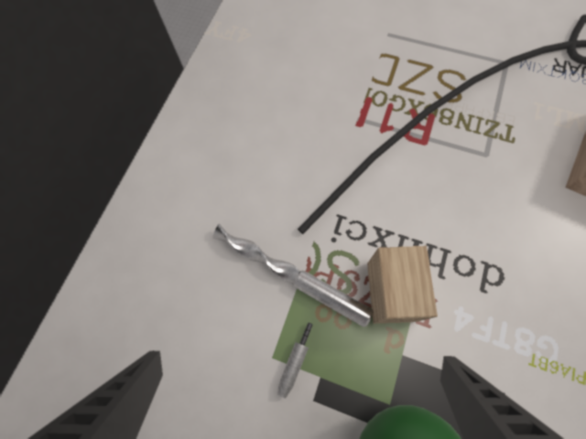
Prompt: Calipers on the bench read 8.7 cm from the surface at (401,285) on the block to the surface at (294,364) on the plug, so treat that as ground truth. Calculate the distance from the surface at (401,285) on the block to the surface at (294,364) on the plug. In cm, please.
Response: 8.7

